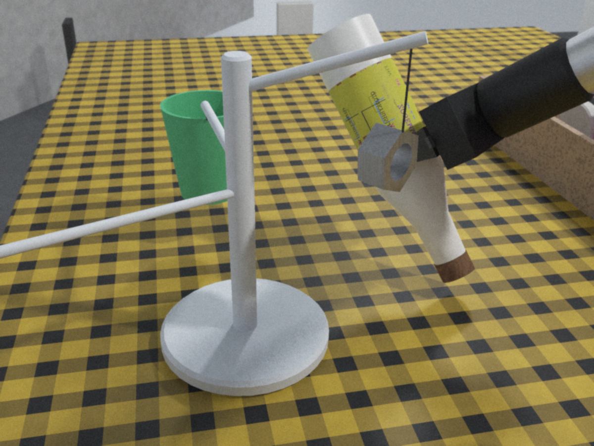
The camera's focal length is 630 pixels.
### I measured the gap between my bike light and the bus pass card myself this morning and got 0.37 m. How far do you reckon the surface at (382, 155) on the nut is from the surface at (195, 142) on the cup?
~0.212 m

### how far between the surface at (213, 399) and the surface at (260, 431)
~0.045 m

